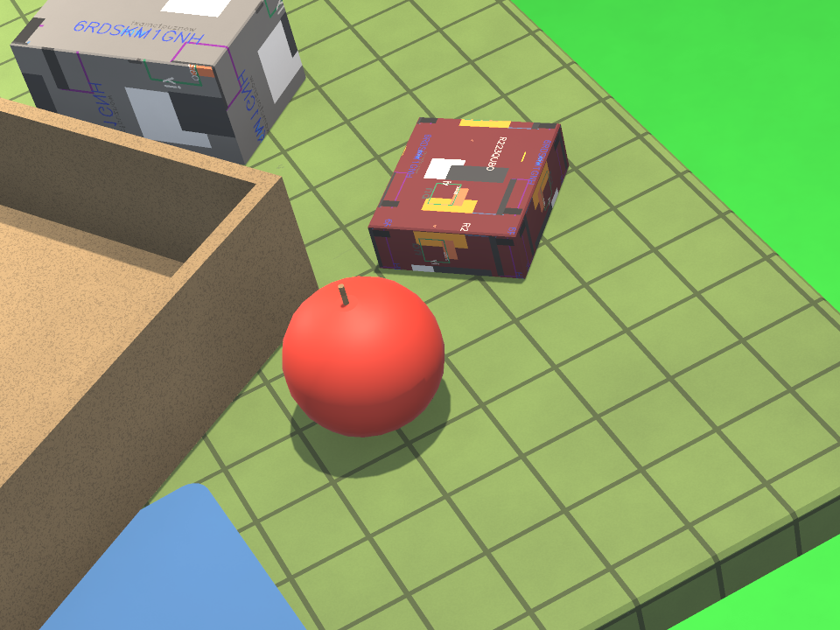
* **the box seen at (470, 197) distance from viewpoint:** 941 millimeters
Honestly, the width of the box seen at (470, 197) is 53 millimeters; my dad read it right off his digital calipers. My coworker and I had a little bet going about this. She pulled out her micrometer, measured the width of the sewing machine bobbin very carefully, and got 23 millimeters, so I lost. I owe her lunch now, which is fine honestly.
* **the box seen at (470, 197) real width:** 53 millimeters
